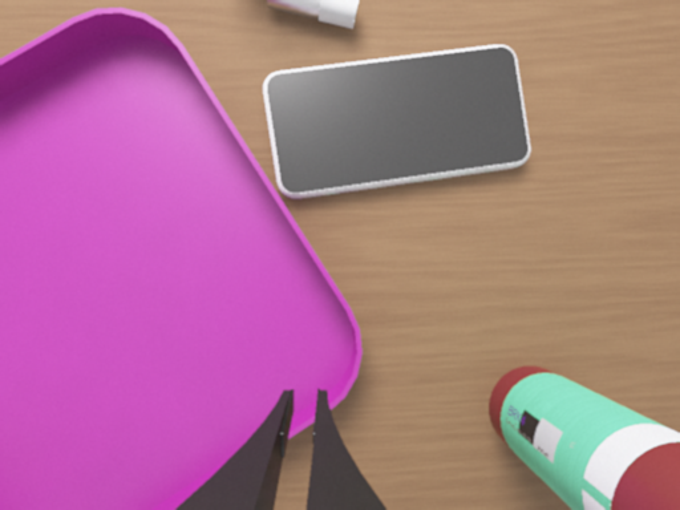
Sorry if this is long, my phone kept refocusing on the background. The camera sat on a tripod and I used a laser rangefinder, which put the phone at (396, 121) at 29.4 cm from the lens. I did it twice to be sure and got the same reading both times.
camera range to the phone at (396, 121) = 29.4 cm
